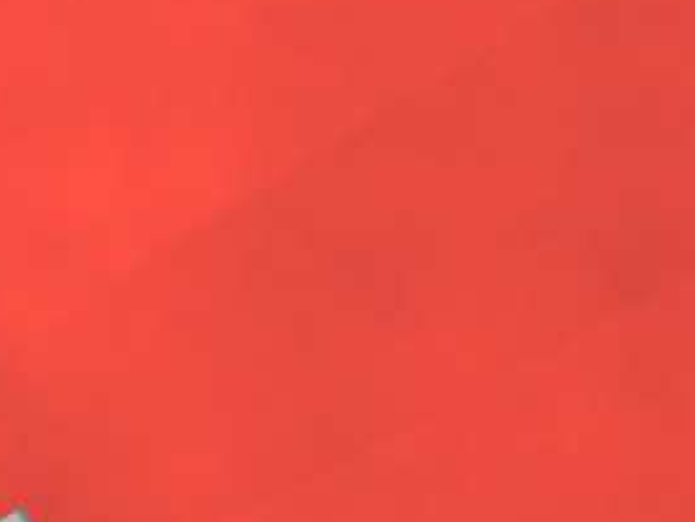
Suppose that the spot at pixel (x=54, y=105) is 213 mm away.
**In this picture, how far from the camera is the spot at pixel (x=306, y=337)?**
~219 mm.

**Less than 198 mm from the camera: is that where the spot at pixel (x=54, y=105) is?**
No.

